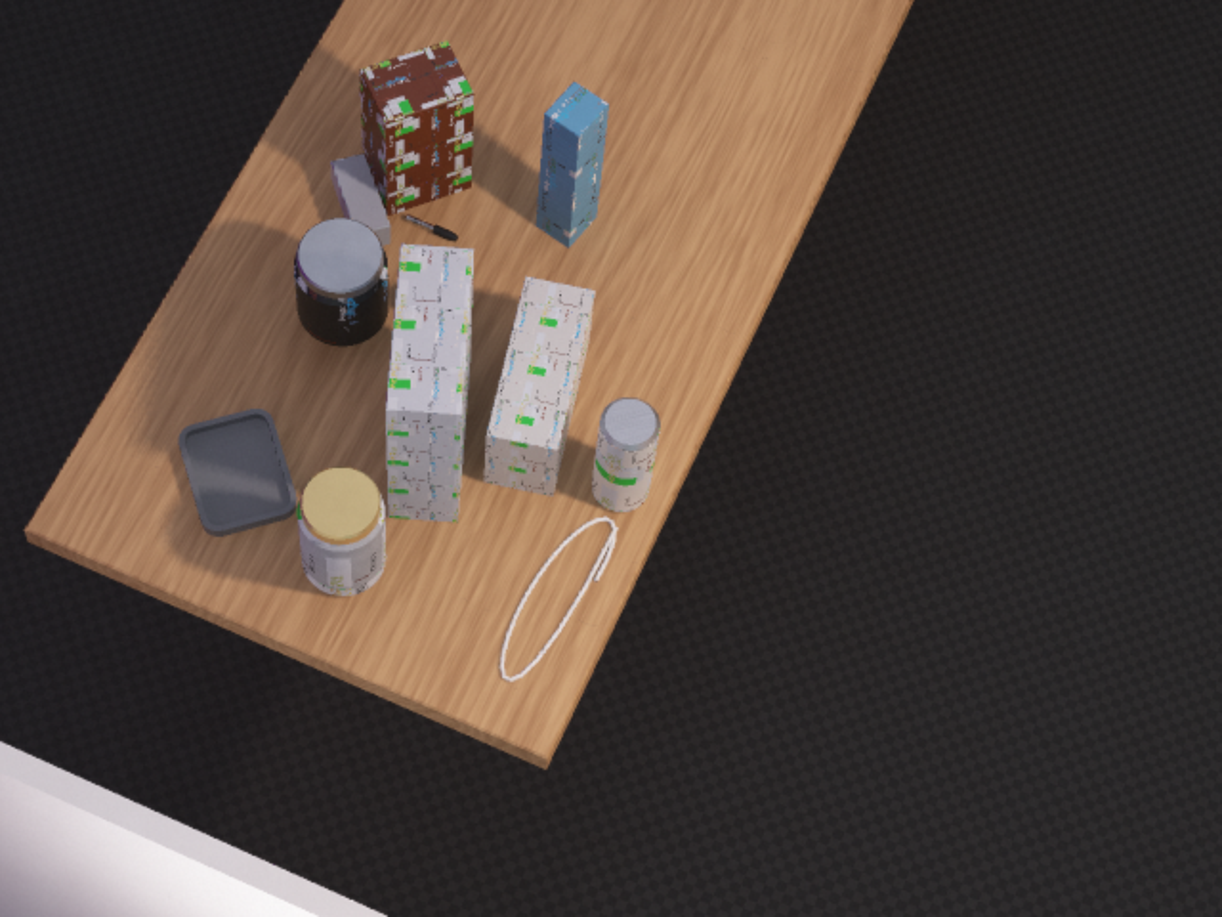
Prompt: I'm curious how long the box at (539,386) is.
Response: 0.19 metres

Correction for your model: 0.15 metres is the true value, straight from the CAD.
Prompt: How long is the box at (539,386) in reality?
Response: 0.15 metres

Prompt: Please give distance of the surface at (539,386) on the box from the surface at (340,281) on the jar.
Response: 0.16 metres

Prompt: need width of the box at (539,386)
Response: 0.05 metres

